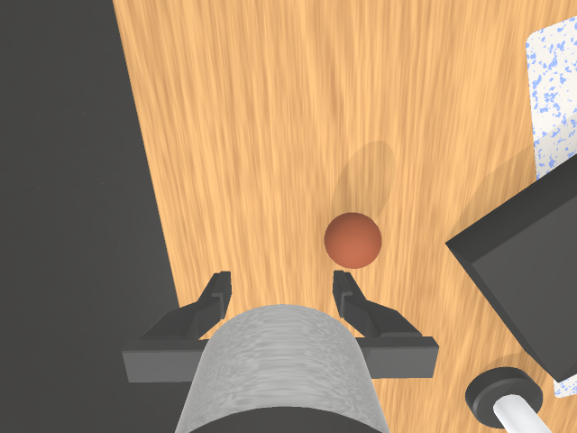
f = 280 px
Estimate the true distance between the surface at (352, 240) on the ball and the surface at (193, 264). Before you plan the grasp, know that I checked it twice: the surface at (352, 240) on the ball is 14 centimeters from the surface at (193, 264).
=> 14 centimeters
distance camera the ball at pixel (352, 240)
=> about 19.1 centimeters
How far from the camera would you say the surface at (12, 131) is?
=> about 87 centimeters
